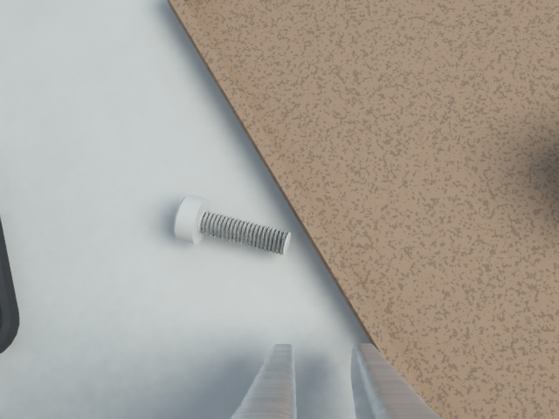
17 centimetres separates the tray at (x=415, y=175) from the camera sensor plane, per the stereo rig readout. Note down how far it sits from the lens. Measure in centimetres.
17 centimetres
